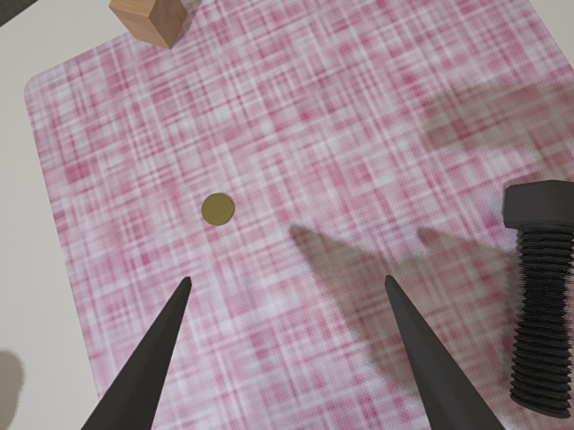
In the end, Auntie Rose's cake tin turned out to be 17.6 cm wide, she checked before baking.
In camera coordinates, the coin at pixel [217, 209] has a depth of 17.3 cm.
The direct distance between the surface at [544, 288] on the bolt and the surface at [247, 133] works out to 15.9 cm.
